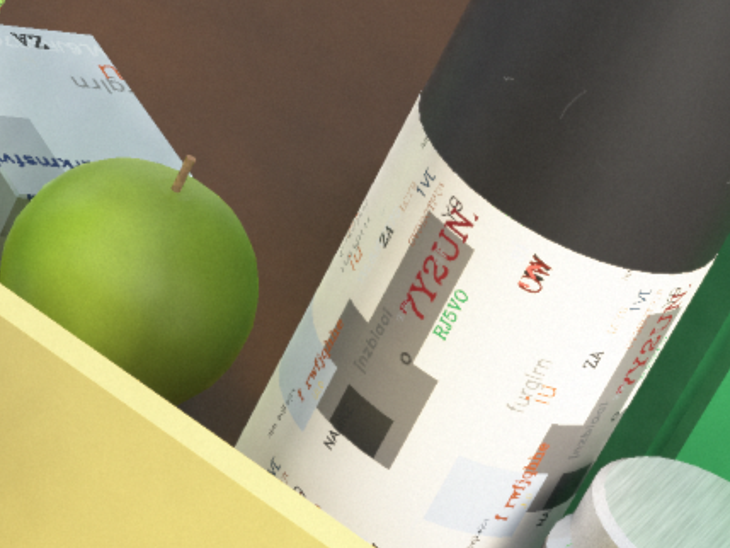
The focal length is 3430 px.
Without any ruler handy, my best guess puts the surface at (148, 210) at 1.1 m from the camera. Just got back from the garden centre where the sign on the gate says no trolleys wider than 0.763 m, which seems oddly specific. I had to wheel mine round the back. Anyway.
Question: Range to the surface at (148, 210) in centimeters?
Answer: 86.7cm.

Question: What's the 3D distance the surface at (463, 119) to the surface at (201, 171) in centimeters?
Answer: 29cm.

